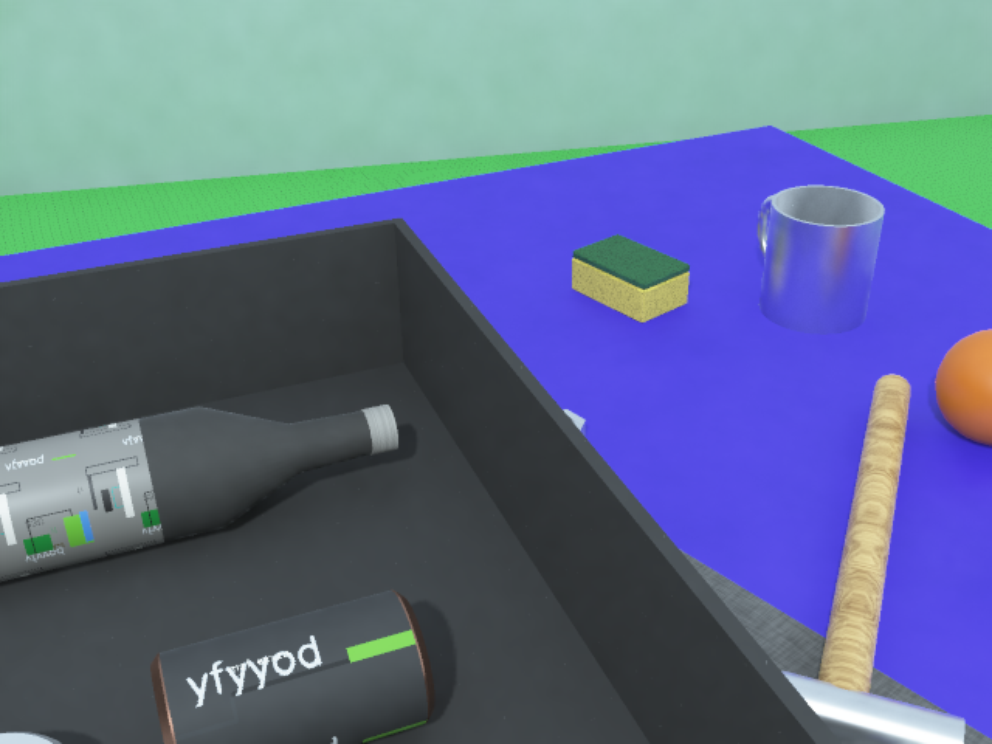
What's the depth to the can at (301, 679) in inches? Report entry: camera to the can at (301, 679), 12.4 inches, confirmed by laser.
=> 12.4 inches.
